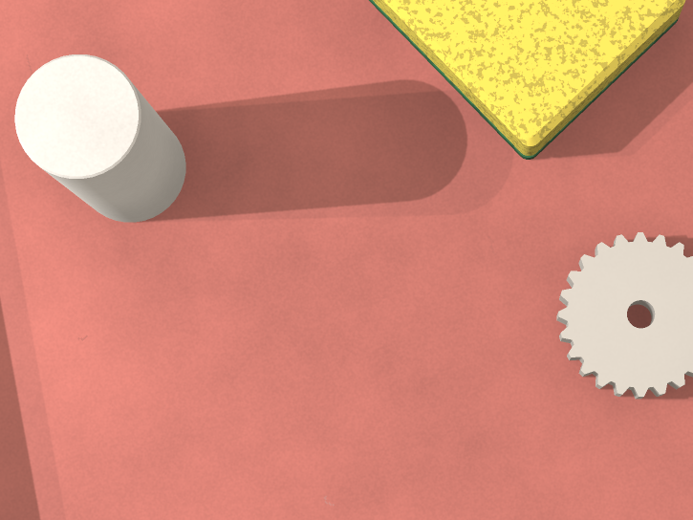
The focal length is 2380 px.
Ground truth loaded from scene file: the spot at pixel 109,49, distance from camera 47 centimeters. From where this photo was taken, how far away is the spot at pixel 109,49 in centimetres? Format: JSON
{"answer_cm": 47}
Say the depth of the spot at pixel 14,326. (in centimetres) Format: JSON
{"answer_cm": 46.5}
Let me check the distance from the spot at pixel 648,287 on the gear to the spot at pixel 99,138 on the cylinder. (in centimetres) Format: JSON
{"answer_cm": 11.2}
